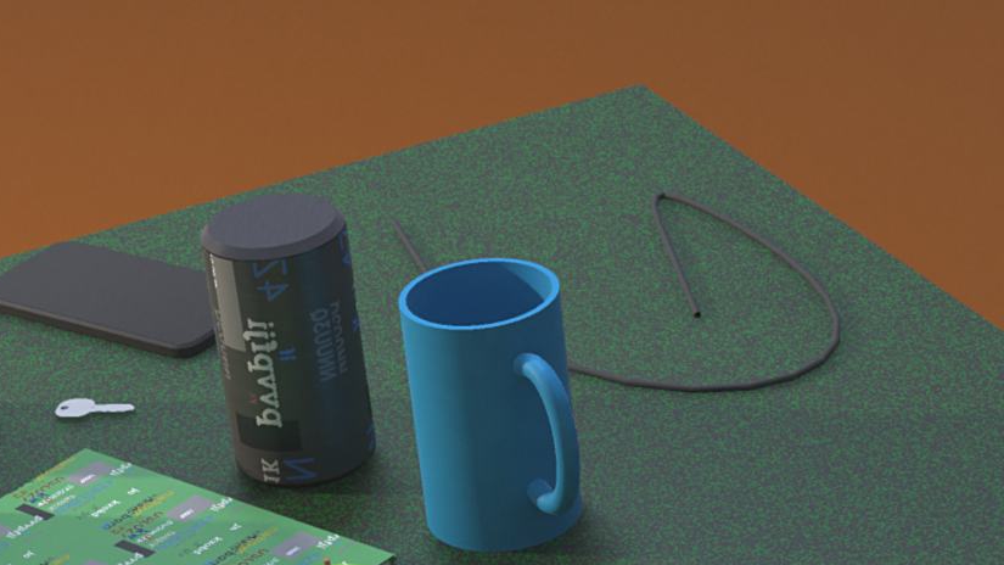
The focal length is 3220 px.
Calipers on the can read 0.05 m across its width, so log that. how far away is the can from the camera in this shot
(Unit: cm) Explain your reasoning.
True span = 5.0 cm (your figure)
Edges: (217, 352), (360, 330)
Span in pixels = √((360 − 217)² + (352 − 330)²) = 145 px
Depth = focal length × true span / span in pixels = 3220 × 5.0 / 145 = 111.0 cm
